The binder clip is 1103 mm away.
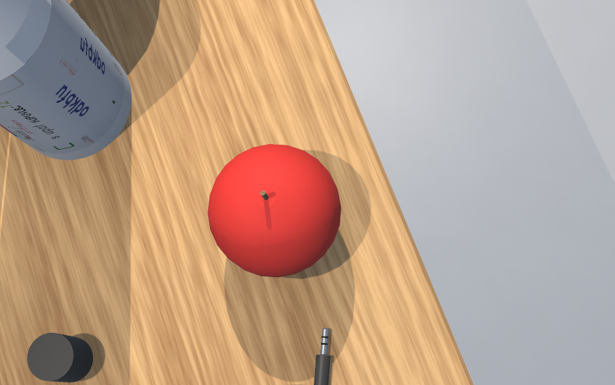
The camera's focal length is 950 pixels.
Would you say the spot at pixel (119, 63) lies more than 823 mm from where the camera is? no
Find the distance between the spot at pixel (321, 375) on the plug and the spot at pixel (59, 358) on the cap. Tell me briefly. I get 134 mm.
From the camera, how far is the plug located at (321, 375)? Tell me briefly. It's 491 mm away.
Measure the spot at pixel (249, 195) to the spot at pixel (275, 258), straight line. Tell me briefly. roughly 33 mm
